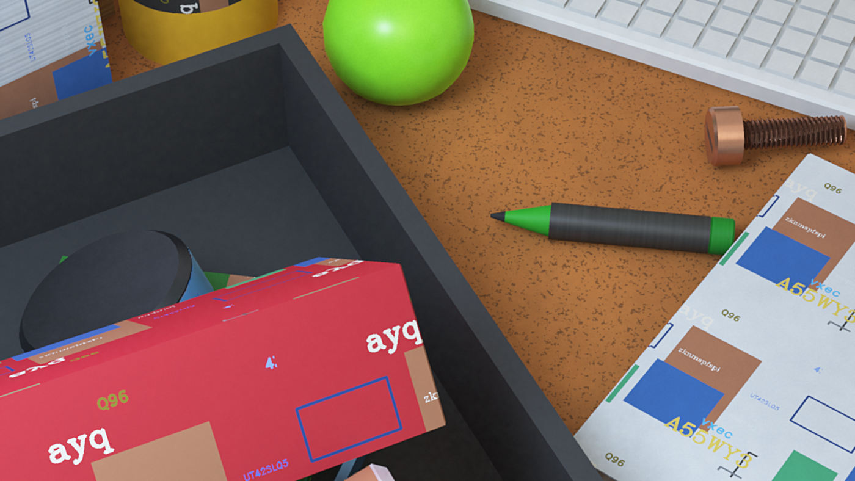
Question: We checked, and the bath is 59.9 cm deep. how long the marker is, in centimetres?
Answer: 12.1 cm.

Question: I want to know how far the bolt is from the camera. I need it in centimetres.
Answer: 93.9 cm.

